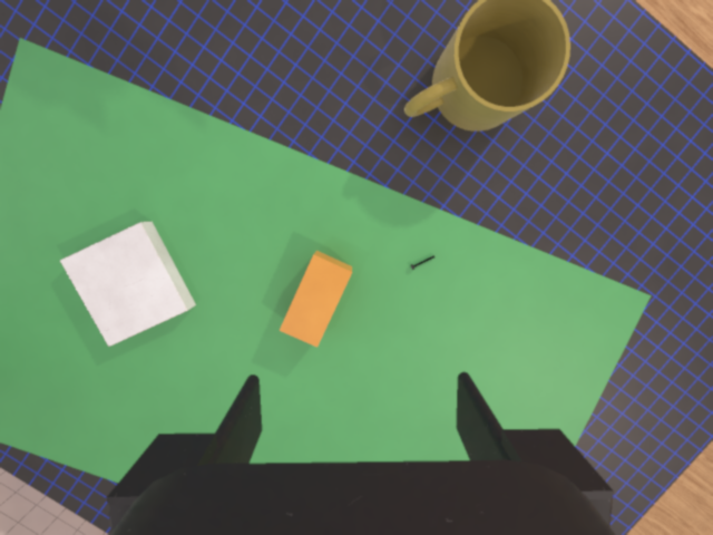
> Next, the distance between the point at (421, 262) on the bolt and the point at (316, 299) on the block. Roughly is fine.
~10cm
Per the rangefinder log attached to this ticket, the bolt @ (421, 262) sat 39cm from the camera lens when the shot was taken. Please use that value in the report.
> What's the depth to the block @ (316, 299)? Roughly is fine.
~36cm
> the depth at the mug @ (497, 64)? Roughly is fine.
~37cm
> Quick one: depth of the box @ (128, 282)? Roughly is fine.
~37cm
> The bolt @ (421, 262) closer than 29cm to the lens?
no
